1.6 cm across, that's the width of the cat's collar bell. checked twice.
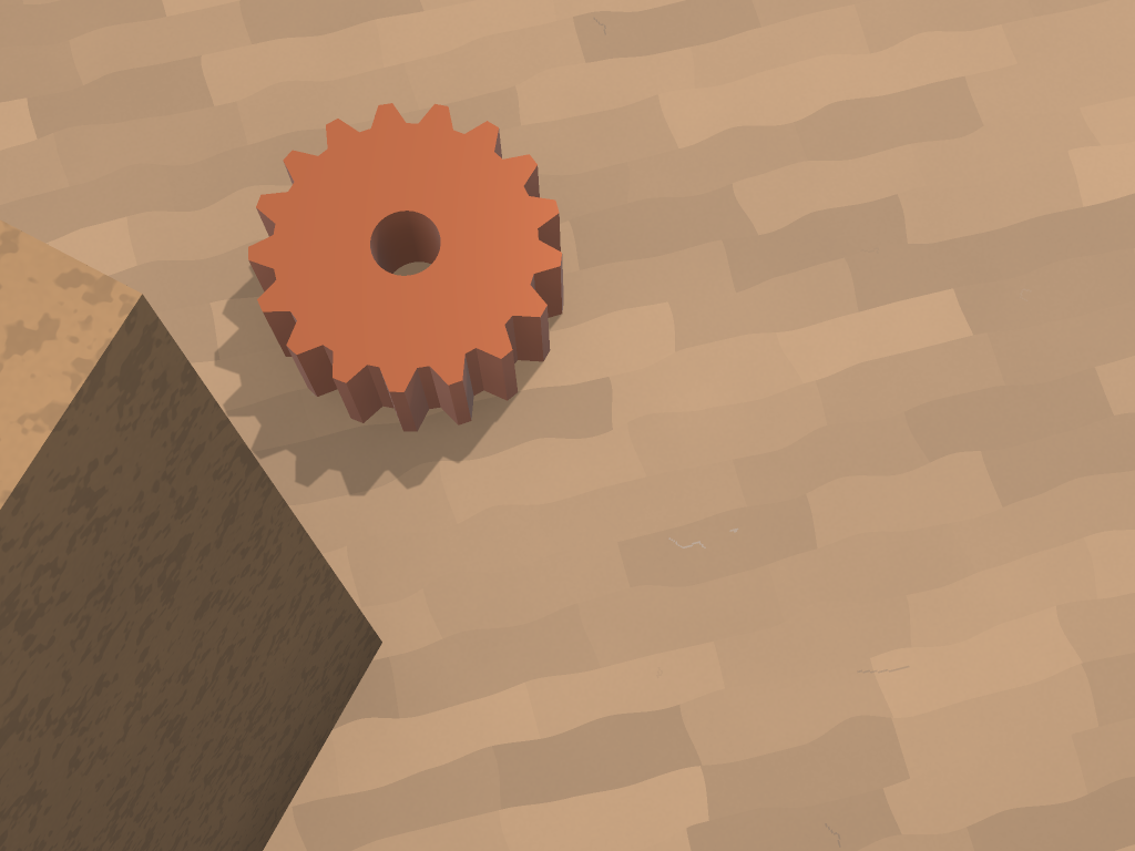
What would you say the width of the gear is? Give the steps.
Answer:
Distance from the camera ≈ 30.2 cm
Edge pixels: (275, 336), (542, 198)
Span in pixels = √((542 - 275)² + (336 - 198)²) = 301 px
Focal length ≈ 1650 px
True span = distance from the camera × span in pixels / focal length = 30.2 × 301 / 1650 = 5.5 cm
